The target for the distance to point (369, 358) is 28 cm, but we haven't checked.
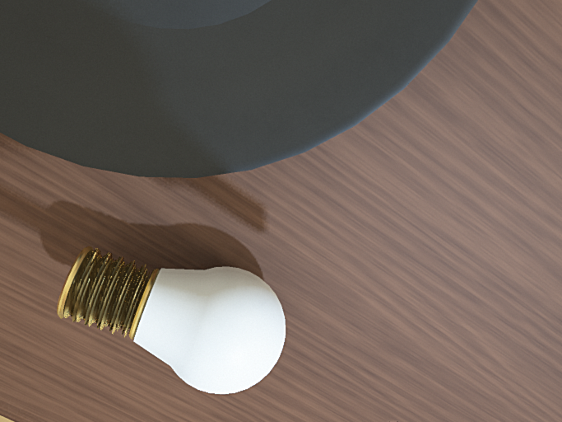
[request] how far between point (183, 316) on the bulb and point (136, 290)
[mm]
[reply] My estimate is 19 millimetres.
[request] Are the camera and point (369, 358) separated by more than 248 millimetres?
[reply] No
